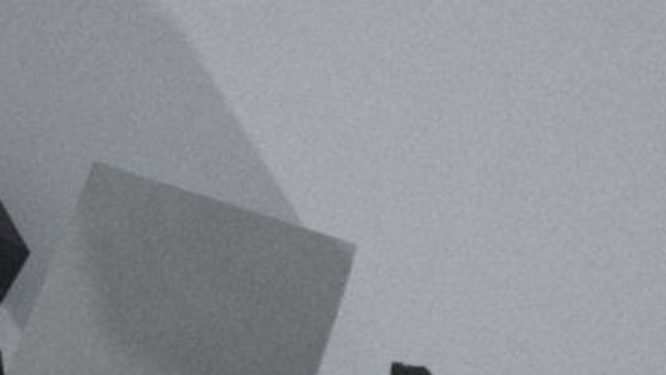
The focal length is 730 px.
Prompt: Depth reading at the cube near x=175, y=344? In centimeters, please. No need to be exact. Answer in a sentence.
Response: The camera is separated from the cube near x=175, y=344 by 12cm.

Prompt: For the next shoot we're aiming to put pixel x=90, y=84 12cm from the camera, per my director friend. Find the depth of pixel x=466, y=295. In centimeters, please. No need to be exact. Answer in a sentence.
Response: Pixel x=466, y=295 has a depth from the camera of 18cm.

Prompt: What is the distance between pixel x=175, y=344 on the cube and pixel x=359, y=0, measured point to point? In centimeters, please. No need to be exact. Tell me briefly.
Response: Straight-line distance, pixel x=175, y=344 on the cube to pixel x=359, y=0: 11cm.

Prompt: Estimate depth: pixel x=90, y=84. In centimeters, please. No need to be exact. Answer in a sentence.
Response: The distance from the camera to pixel x=90, y=84 is 19cm.

